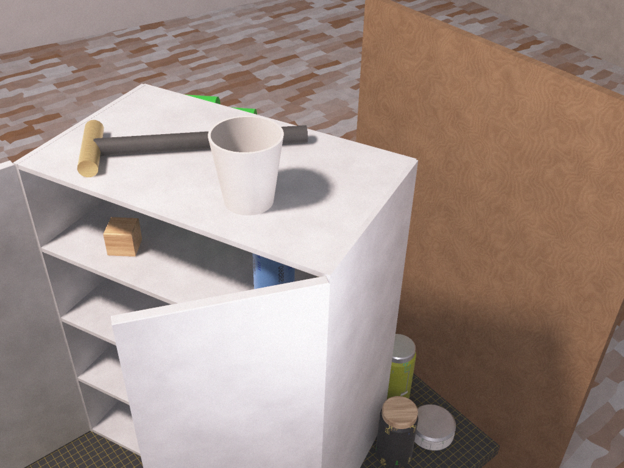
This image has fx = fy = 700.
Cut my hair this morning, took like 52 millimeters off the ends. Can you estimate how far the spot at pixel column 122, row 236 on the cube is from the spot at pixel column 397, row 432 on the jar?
About 569 millimeters.

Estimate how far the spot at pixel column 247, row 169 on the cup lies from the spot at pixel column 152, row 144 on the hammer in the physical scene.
About 213 millimeters.

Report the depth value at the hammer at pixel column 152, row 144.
About 969 millimeters.

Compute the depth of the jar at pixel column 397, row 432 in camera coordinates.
About 1202 millimeters.

